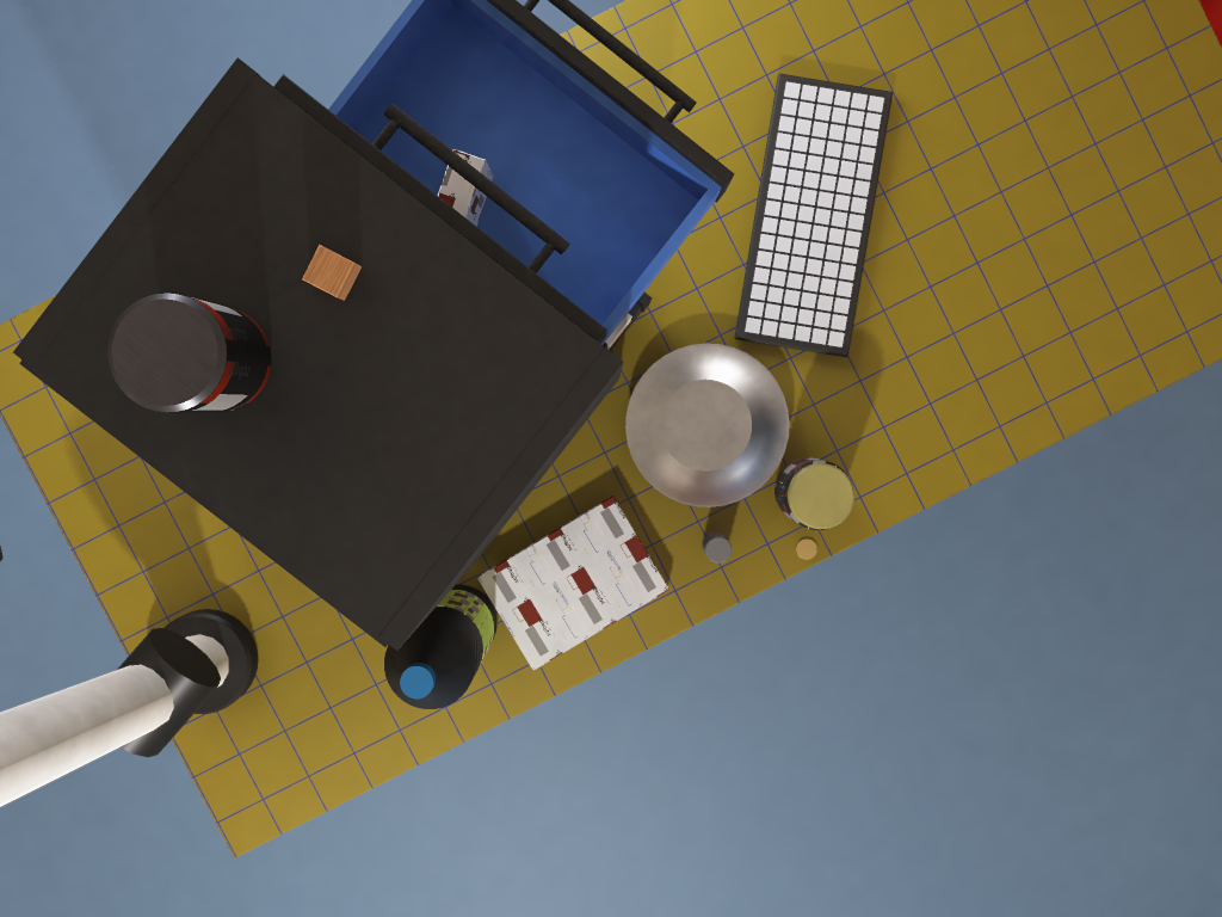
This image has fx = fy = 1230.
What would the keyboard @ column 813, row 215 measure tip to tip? 0.302 m.
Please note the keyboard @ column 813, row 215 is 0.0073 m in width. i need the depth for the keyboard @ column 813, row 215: 1.389 m.
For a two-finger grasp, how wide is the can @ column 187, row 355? 0.07 m.
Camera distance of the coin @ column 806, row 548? 1.416 m.
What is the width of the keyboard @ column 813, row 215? Roughly 0.127 m. The 0.0073 m figure must have the wrong number or unit.
